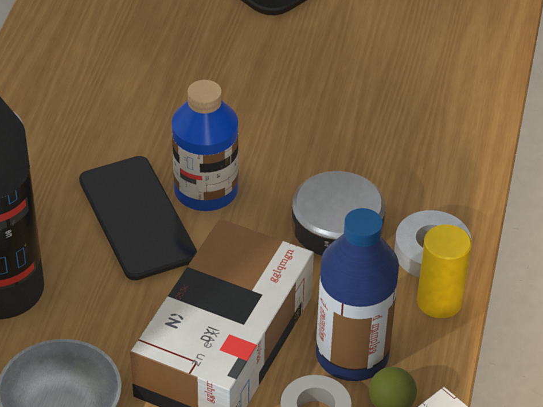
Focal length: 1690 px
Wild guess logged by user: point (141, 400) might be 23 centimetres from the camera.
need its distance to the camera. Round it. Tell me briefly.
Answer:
Around 142 centimetres.
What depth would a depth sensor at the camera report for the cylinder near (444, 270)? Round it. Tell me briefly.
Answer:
Around 144 centimetres.
